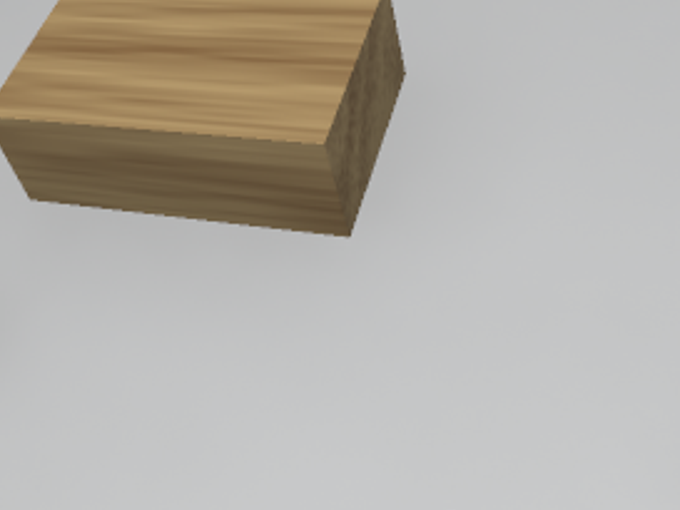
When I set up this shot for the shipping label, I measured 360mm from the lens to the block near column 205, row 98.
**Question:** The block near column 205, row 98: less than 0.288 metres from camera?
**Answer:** nope

